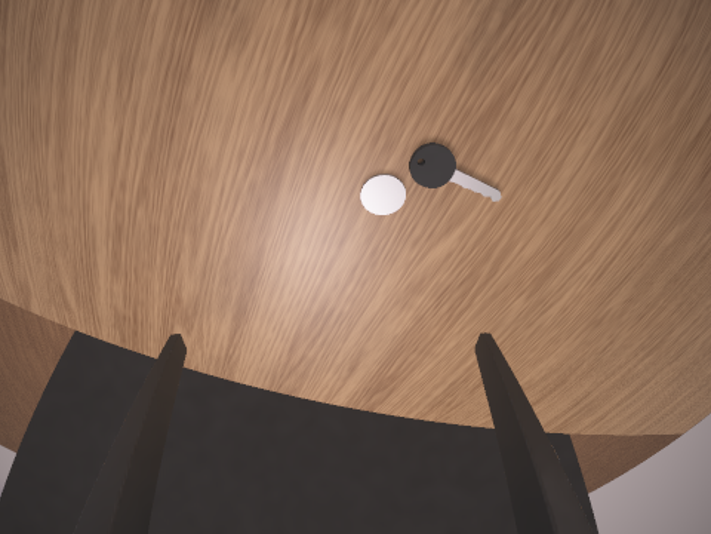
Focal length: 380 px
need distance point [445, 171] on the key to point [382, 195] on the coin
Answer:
around 0.035 meters
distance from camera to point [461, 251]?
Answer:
around 0.223 meters
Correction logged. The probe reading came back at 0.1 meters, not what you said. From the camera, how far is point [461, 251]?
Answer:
0.1 meters
